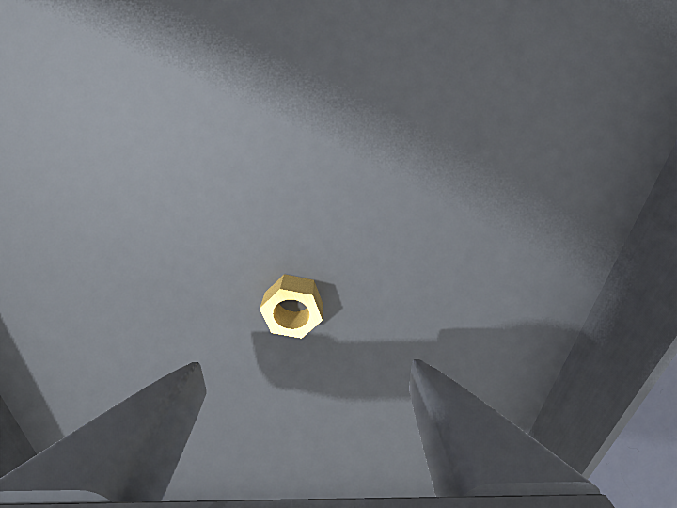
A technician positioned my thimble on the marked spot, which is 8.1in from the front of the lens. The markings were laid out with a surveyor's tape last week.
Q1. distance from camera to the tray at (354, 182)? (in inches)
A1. 3.9

